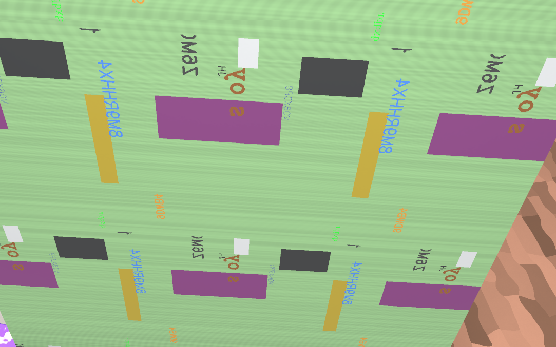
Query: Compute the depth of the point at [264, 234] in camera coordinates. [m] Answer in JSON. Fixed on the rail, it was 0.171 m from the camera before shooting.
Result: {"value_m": 0.171}
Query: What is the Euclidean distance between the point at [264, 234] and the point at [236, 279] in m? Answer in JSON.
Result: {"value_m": 0.023}
